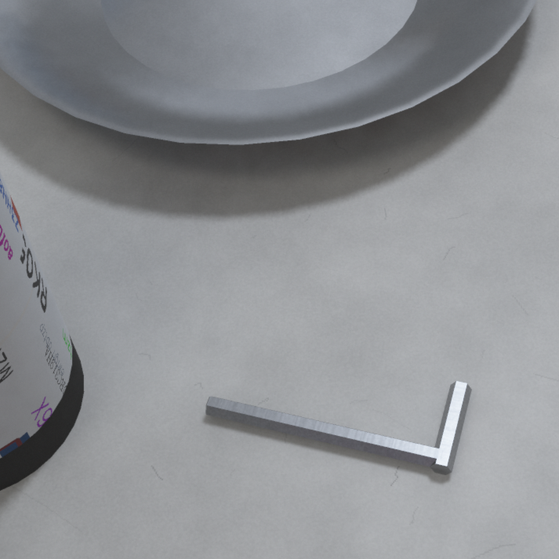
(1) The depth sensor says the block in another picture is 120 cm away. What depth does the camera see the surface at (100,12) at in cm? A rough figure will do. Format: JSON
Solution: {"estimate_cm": 41}
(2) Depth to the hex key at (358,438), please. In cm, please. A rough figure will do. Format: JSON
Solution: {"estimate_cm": 28}
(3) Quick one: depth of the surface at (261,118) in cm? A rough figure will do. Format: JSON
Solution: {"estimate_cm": 35}
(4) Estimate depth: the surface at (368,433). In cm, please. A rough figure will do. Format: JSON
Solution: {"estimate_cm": 29}
